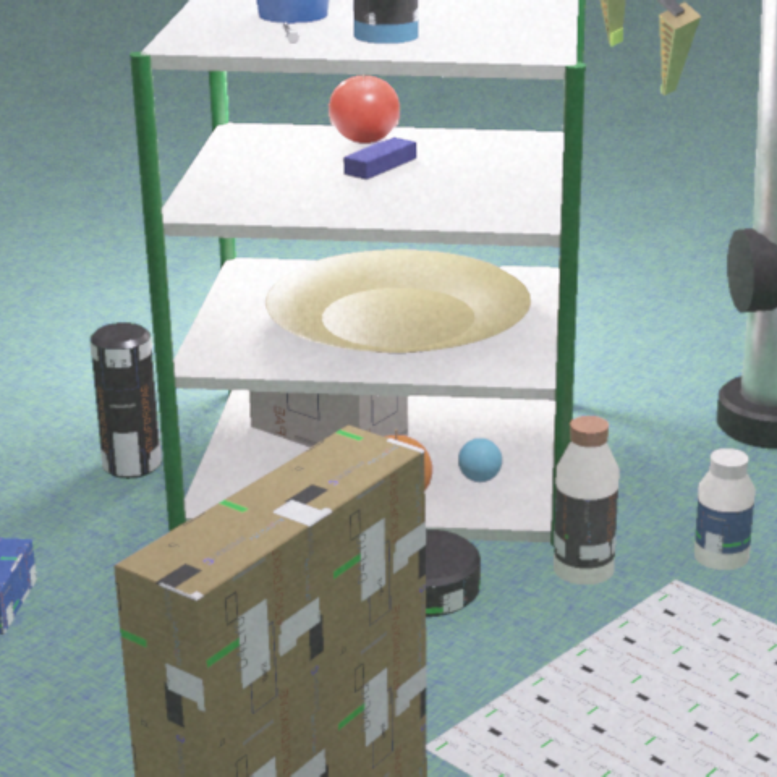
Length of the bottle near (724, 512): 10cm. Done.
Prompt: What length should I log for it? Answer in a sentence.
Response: The stated value is 10cm.

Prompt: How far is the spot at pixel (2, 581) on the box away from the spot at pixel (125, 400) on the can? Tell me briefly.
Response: 24cm

